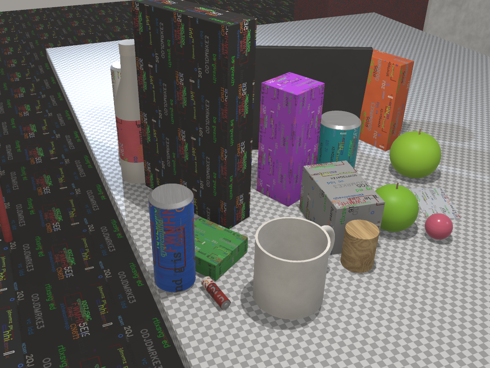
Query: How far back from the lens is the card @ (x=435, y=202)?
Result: 870 millimetres.
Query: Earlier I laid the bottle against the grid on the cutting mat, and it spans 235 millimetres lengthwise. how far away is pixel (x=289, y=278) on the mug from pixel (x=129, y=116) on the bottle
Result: 384 millimetres.
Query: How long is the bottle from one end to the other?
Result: 235 millimetres.
